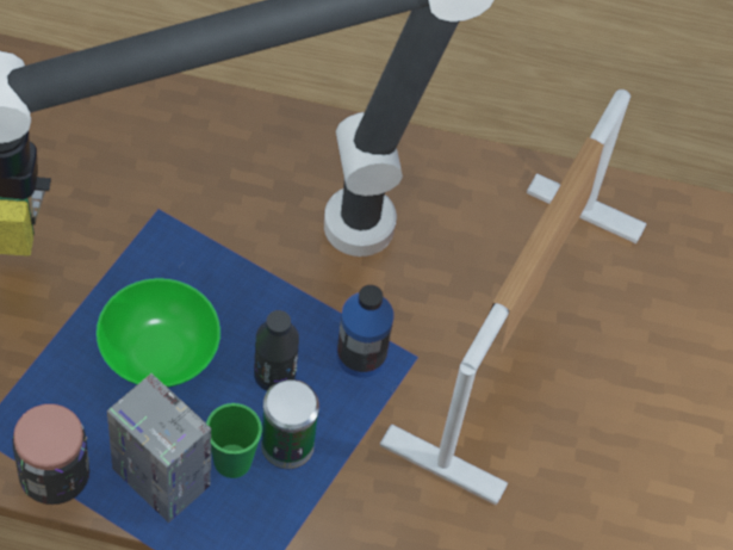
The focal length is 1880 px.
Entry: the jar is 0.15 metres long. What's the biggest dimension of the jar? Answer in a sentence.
Along its longest axis, the jar measures 0.15 metres.
